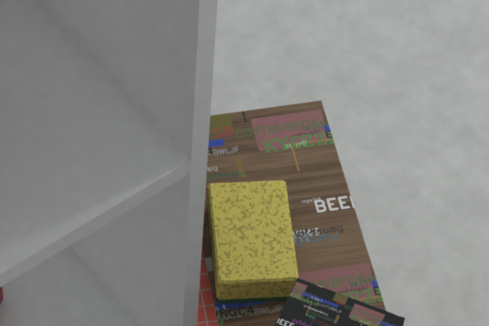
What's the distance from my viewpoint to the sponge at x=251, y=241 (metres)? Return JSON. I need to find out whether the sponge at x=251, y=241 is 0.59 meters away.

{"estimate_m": 1.61}

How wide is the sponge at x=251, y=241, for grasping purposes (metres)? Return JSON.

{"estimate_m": 0.08}

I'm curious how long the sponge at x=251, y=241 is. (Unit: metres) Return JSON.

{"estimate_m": 0.12}

